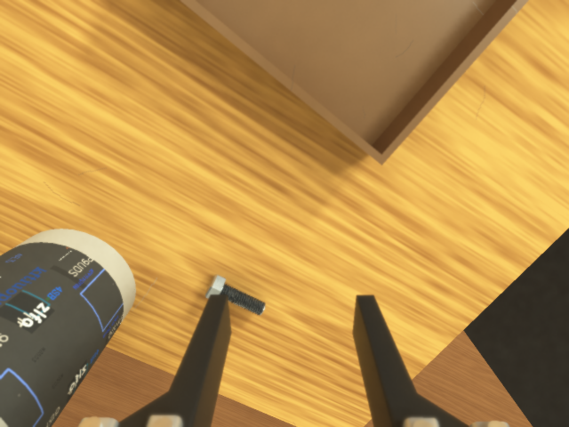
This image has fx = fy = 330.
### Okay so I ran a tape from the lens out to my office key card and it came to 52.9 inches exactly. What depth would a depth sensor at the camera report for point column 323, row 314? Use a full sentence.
The camera is separated from point column 323, row 314 by 7.3 inches.

